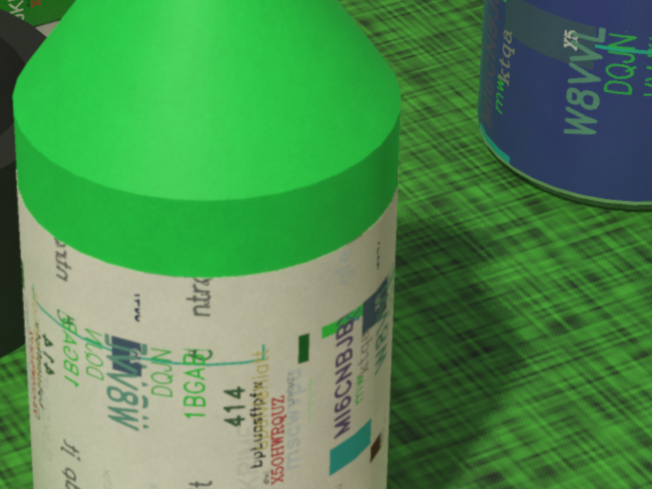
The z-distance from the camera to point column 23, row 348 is 596 mm.
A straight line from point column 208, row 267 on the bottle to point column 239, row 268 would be 5 mm long.
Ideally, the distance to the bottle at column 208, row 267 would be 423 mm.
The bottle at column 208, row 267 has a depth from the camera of 454 mm.
